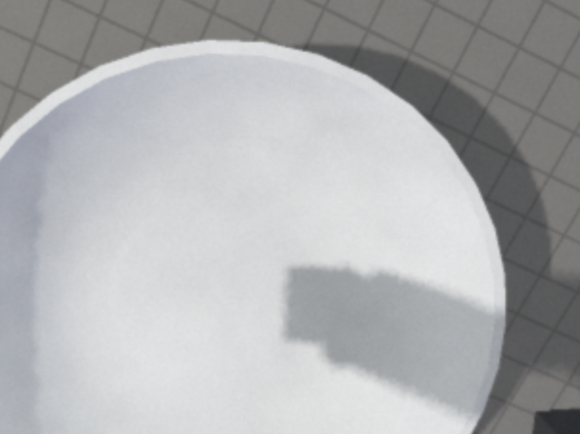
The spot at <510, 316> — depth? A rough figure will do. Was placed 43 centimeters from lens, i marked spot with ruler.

43 centimeters

